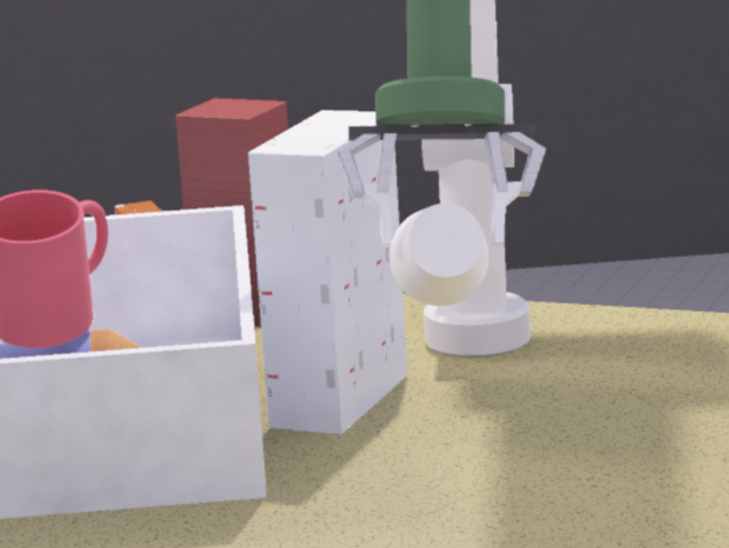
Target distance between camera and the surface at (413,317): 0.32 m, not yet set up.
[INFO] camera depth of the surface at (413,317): 2.13 m
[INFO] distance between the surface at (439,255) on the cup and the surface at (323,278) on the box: 0.38 m
